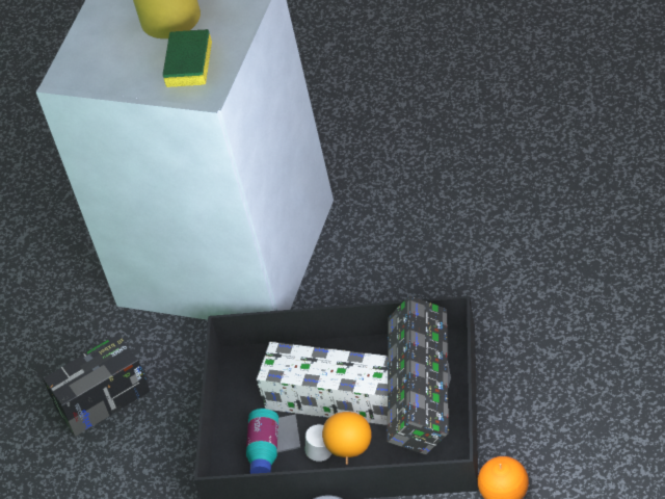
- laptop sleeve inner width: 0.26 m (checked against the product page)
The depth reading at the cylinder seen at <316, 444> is 2.95 m.
